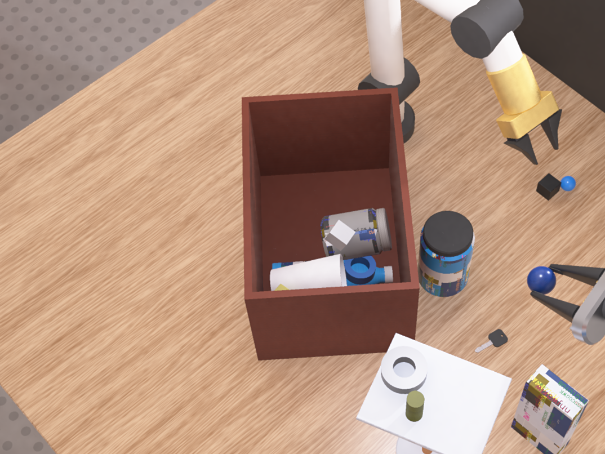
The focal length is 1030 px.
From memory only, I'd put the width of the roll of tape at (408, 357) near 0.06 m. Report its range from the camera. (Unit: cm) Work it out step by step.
Actual span ~ 6.4 cm
Edges: (381, 370), (427, 370)
Apparent span = 427 - 381 = 46 px
Depth = focal length * actual span / apparent span = 1030 * 6.4 / 46 = 143.3 cm
